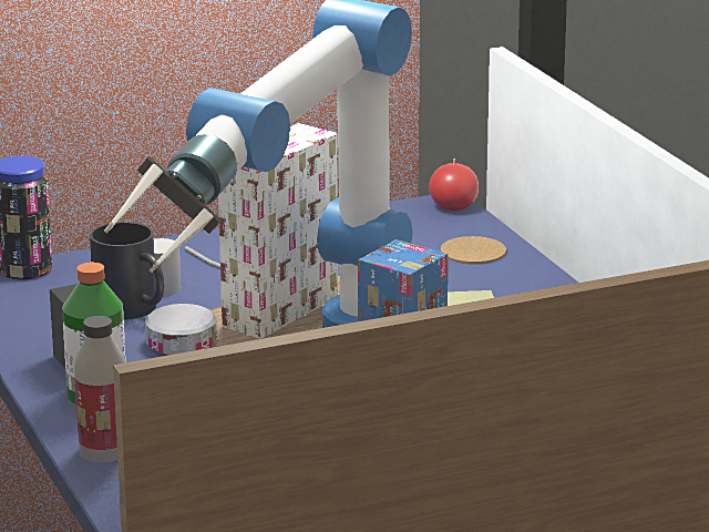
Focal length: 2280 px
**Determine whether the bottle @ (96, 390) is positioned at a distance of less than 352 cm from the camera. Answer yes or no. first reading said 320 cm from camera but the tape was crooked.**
Yes.

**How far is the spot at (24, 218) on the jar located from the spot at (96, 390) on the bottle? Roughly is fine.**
About 51 cm, straight-line.

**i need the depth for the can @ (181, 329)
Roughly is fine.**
That's 268 cm.

